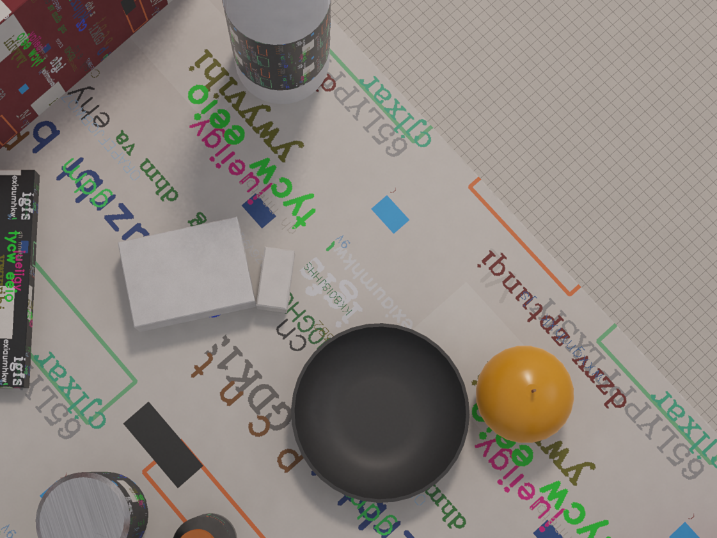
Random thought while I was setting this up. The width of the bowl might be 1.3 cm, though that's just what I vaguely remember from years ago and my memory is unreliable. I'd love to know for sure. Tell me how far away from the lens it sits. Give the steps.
Real size ≈ 15.2 cm
Edge pixels: (300, 373), (460, 452)
Size in pixels = √((460 - 300)² + (452 - 373)²) = 178 px
Focal length ≈ 1190 px
Depth = focal length × real size / size in pixels = 1190 × 15.2 / 178 = 101.6 cm
